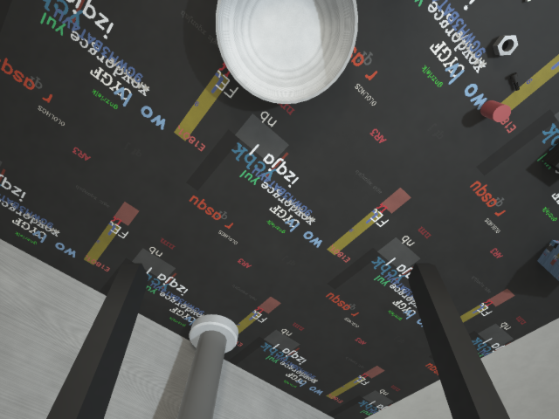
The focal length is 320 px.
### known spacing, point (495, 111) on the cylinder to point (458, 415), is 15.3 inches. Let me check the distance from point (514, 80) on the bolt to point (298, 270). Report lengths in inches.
15.2 inches.

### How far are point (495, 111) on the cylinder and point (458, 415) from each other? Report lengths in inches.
15.3 inches.

